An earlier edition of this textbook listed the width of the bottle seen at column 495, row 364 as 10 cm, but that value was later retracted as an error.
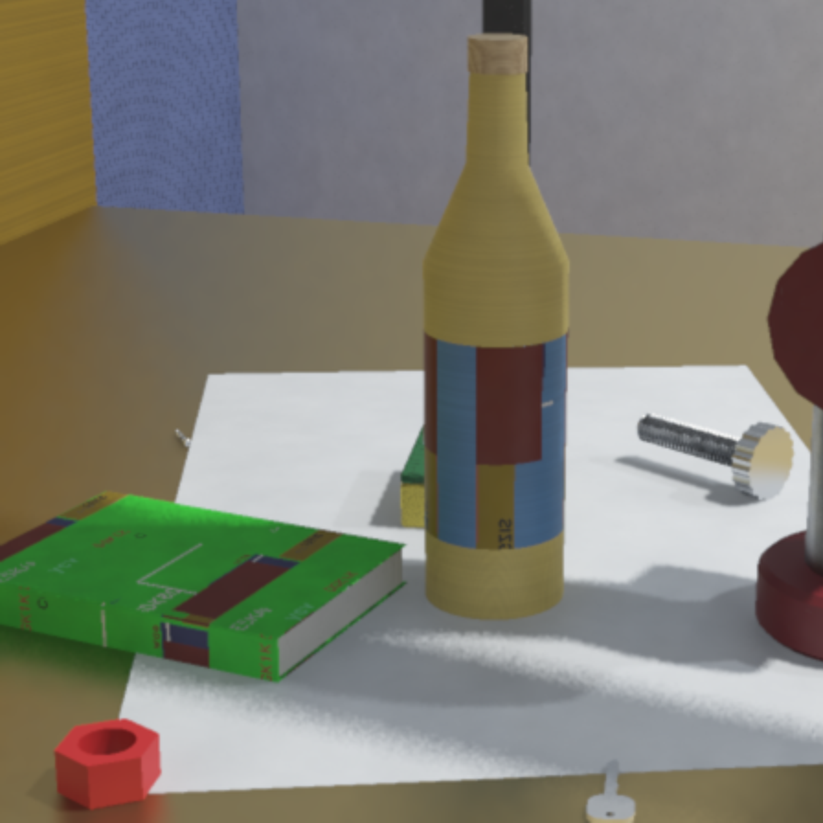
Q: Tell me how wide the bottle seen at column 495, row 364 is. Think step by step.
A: Distance ≈ 94.1 cm
Edges: (423, 326), (566, 326)
Size in the image = 566 - 423 = 143 px
Focal length ≈ 1830 px
True size = distance · size in the image / focal length = 94.1 · 143 / 1830 = 7.4 cm
